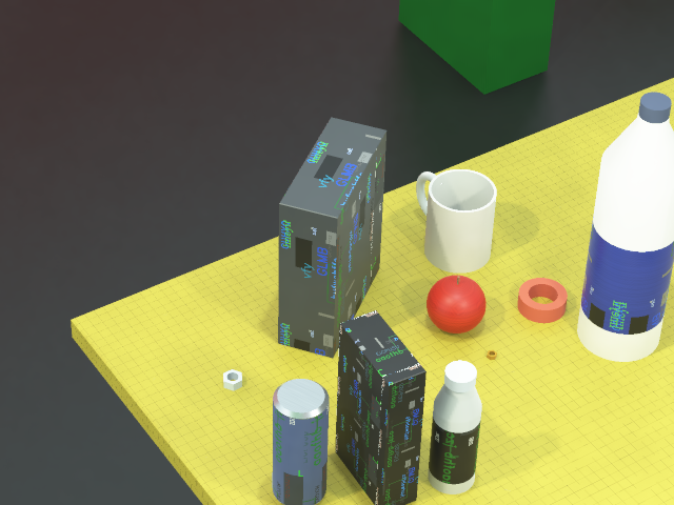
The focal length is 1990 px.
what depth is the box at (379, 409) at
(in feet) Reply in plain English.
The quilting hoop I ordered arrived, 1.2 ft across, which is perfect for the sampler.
I'd estimate 6.1 ft.
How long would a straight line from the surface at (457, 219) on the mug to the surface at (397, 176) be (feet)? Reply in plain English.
Looks like 4.1 ft.
